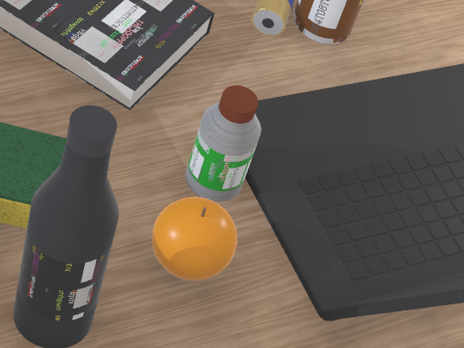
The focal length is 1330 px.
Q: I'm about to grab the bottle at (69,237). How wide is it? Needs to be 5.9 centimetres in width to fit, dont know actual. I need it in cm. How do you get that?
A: Depth ≈ 91.8 cm
Edges: (29, 216), (113, 237)
Size in the image = sqrt((113 - 29)^2 + (237 - 216)^2) = 87 px
Actual size = depth * size in the image / focal length = 91.8 * 87 / 1330 = 6.0 cm
